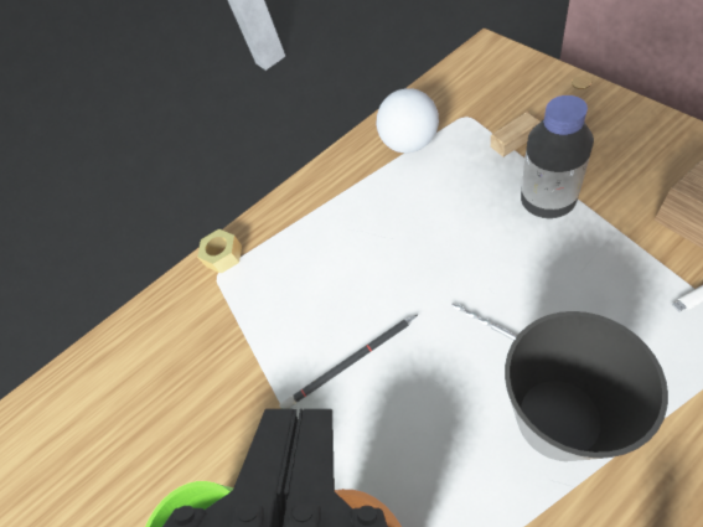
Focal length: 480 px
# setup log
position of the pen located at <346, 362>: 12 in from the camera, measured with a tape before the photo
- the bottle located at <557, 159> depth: 11.2 in
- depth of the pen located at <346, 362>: 12 in
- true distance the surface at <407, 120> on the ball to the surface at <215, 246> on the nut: 7 in
